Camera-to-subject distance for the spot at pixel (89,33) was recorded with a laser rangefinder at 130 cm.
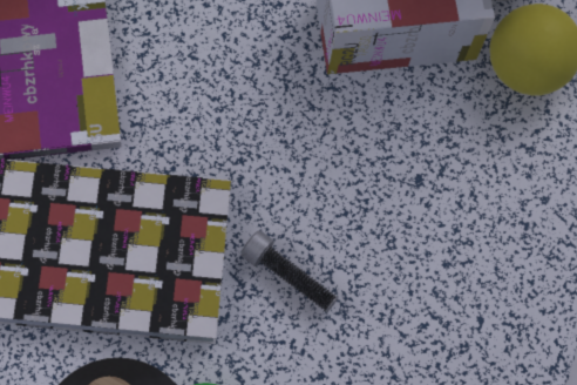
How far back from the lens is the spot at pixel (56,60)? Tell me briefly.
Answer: That's 129 cm.
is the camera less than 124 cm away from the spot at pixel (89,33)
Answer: no
